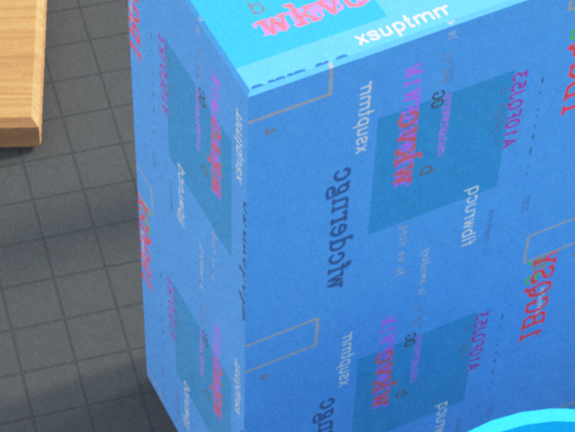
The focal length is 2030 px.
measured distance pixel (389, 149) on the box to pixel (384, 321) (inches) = 2
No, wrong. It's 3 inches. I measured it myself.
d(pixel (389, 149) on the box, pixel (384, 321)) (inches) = 3
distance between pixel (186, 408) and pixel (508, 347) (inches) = 4
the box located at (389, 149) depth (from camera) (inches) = 21
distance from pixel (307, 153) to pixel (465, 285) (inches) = 4
